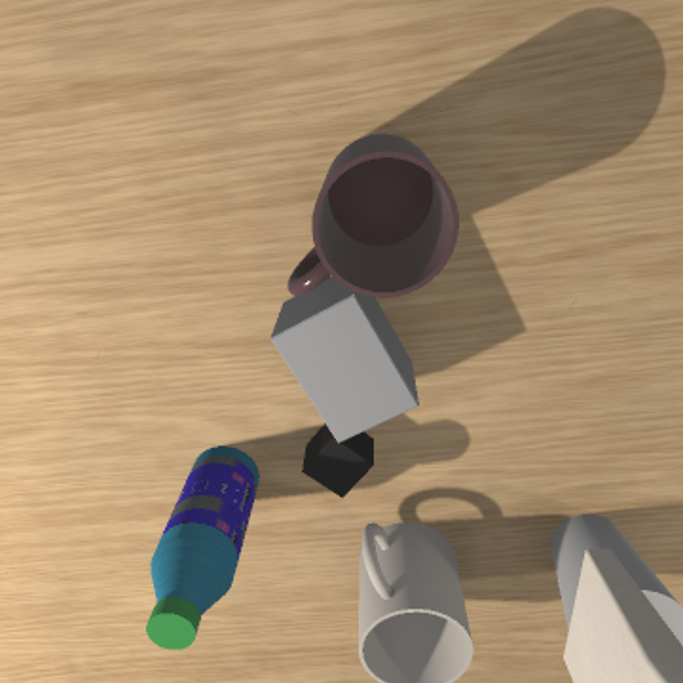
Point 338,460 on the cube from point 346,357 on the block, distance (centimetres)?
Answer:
10.4 centimetres
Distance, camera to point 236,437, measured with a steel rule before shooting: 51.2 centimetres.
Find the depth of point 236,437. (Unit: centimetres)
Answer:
51.2 centimetres
